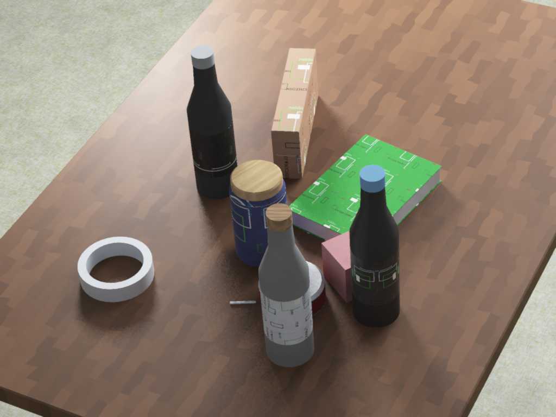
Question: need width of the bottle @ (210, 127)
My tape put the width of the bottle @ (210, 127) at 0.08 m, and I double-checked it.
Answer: 0.08 m.

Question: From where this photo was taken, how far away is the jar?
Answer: 2.62 m.

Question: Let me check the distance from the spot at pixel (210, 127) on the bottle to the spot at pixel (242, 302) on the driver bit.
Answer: 0.33 m.

